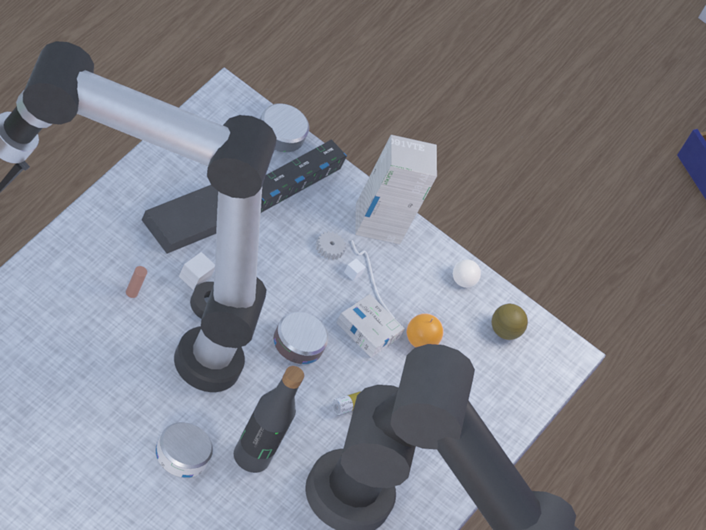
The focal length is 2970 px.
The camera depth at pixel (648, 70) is 21 feet.
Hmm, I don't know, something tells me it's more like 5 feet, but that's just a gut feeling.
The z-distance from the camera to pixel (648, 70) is 21 feet.
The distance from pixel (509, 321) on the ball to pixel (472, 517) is 3 feet.
